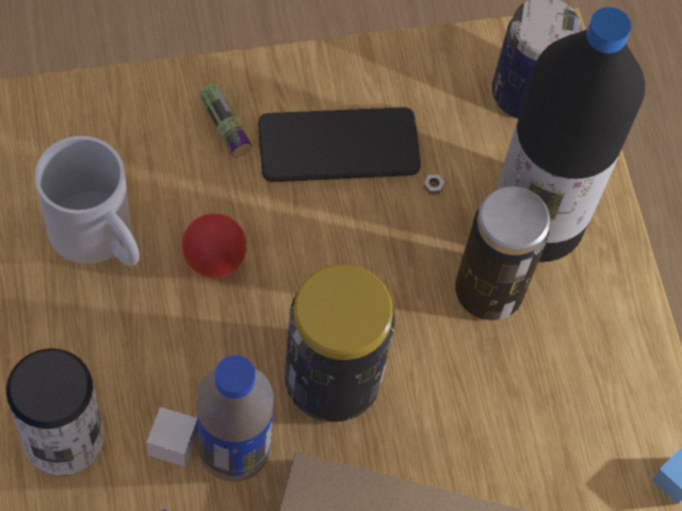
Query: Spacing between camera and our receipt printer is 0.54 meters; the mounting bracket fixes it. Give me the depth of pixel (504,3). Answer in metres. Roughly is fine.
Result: 2.5 meters
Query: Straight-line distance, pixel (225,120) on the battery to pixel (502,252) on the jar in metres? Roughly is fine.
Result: 0.3 meters
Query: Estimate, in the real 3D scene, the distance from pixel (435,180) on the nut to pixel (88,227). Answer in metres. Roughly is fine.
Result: 0.3 meters
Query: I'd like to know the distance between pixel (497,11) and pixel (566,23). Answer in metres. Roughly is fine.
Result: 1.1 meters
